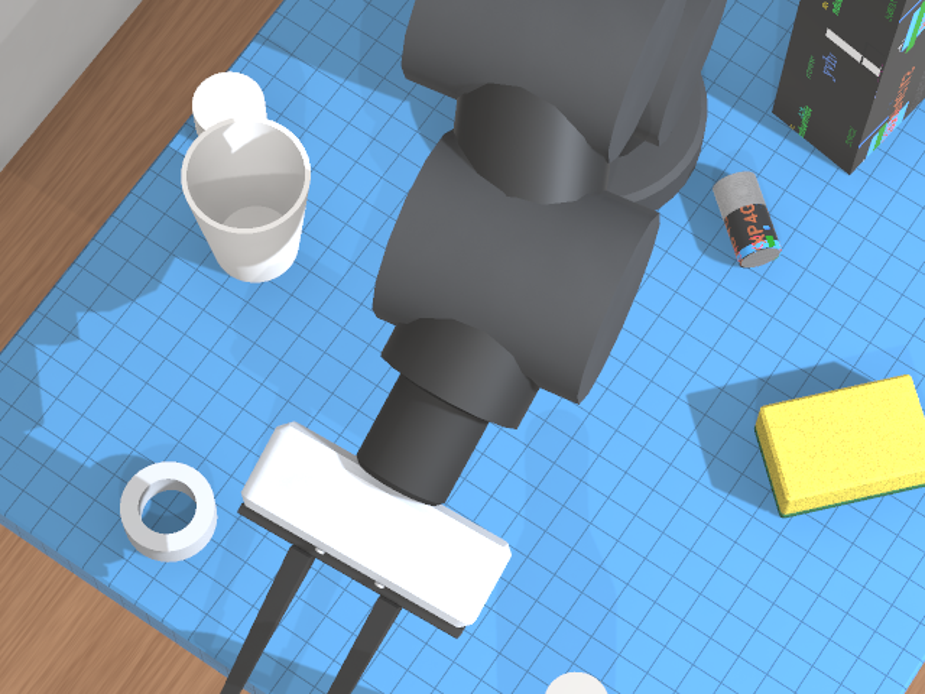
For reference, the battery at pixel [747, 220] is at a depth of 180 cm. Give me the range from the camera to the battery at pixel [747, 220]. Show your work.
Depth ≈ 180.0 cm (as stated)
So the depth is 180.0 cm.
